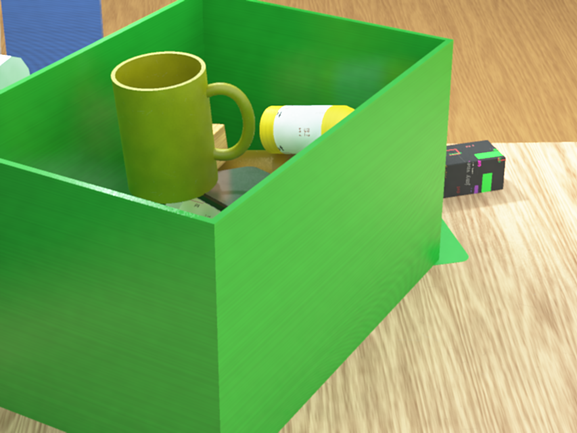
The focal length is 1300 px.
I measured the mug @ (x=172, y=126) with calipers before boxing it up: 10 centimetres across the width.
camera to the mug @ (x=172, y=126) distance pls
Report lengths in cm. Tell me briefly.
95.4 cm from the camera.
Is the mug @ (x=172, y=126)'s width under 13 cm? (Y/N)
Y
